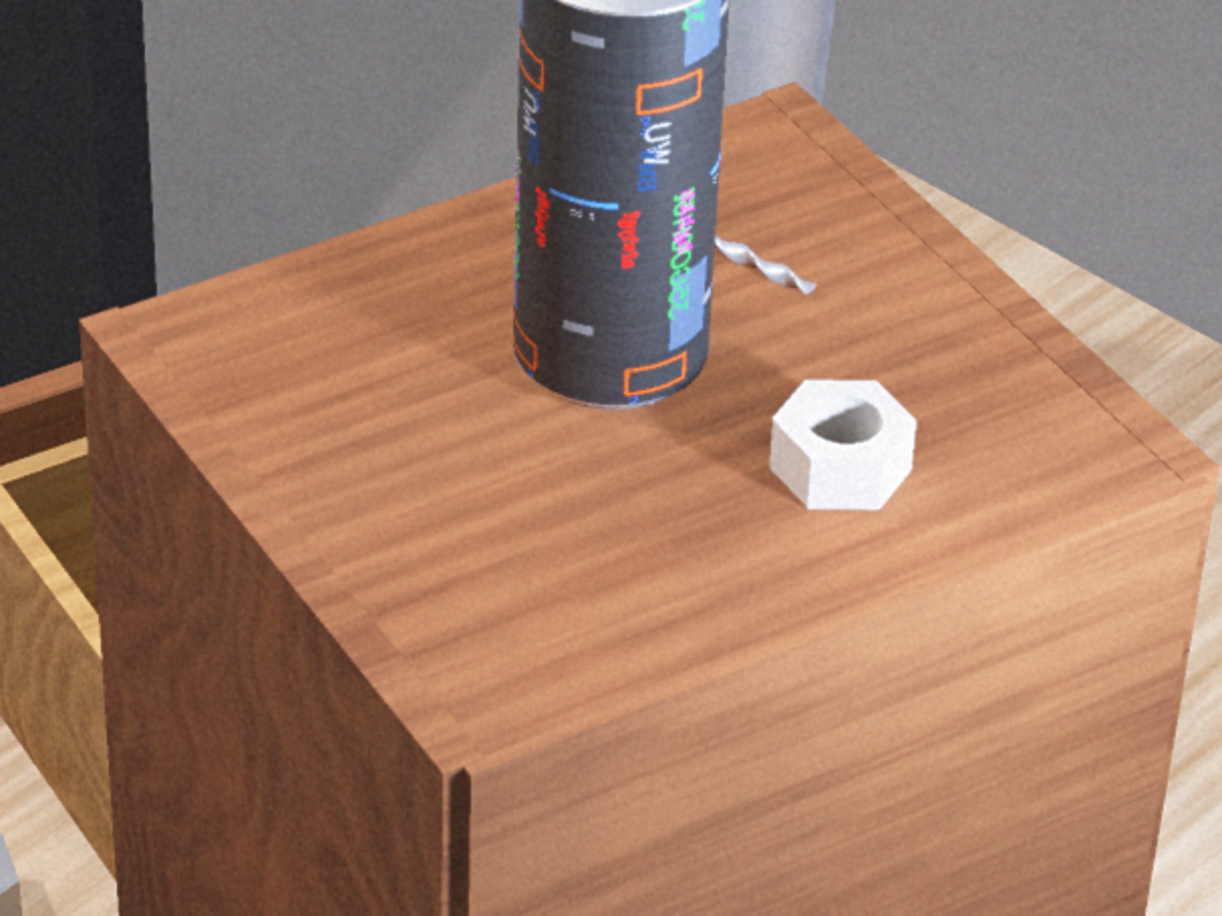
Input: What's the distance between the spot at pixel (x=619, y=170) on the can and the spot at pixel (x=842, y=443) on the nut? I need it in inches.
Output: About 4.1 inches
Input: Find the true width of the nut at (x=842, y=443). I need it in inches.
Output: About 1.4 inches
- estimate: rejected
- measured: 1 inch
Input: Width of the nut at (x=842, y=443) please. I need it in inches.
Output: 1 inch
